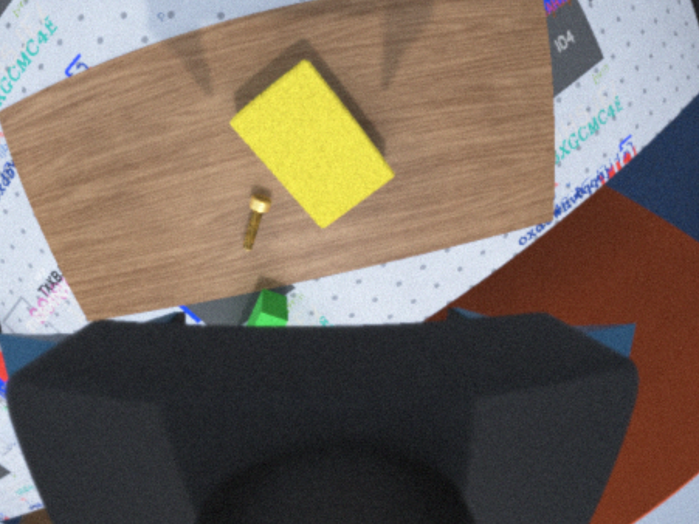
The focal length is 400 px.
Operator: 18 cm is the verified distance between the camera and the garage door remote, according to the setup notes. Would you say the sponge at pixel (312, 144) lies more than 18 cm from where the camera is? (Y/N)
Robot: Y
